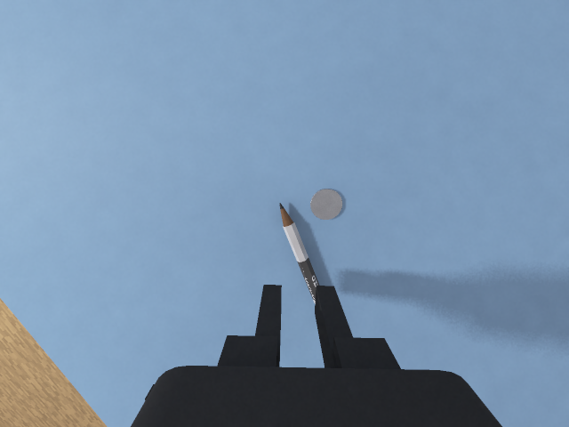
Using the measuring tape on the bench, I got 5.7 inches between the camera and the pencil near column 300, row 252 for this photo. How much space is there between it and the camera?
5.7 inches

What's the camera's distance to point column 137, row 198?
~5.8 inches

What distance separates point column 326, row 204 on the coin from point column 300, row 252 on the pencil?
~1.4 inches

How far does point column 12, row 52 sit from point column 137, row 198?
~3.9 inches

